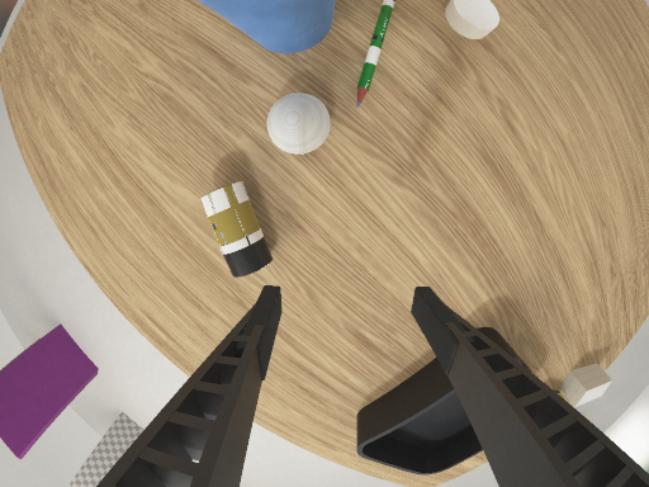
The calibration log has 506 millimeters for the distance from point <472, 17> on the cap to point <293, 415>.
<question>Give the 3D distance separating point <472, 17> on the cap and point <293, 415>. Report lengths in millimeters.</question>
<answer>506 millimeters</answer>
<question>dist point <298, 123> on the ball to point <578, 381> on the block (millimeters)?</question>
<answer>543 millimeters</answer>
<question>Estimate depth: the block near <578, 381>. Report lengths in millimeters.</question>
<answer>237 millimeters</answer>
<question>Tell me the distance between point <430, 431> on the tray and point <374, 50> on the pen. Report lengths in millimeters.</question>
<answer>489 millimeters</answer>
